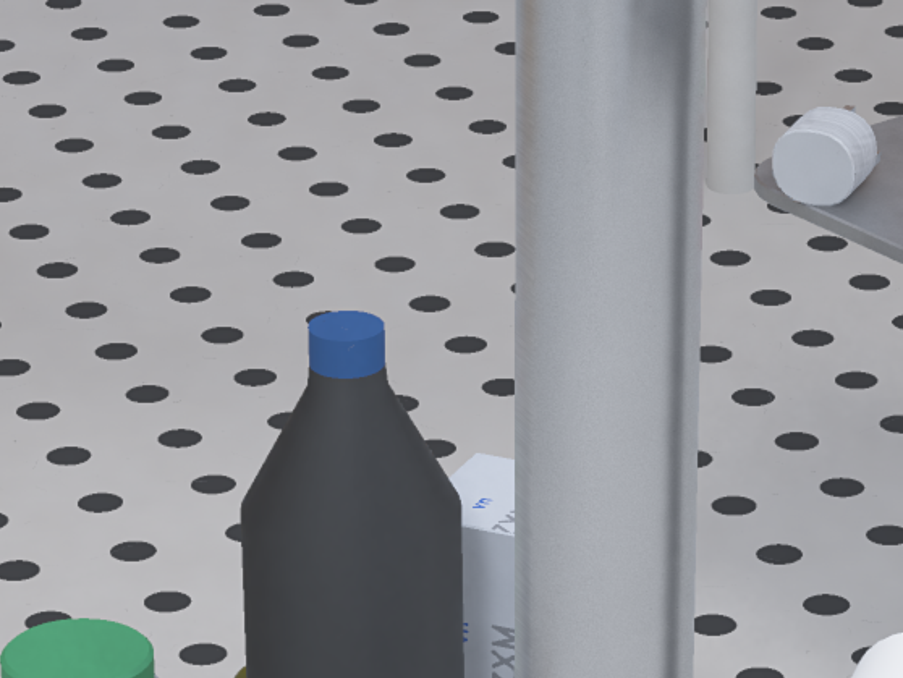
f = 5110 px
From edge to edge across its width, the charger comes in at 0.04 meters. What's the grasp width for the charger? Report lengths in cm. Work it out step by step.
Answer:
Physical size = 4.0 cm (given)
Answer: 4.0 cm
